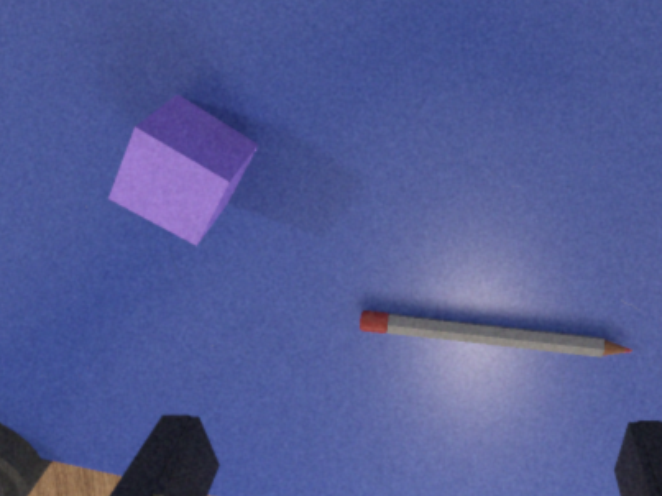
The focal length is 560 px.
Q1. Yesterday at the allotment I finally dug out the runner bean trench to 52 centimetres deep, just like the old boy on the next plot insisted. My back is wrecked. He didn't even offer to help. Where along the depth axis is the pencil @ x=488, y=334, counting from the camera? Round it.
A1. About 25 centimetres

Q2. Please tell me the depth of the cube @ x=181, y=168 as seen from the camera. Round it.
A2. About 21 centimetres

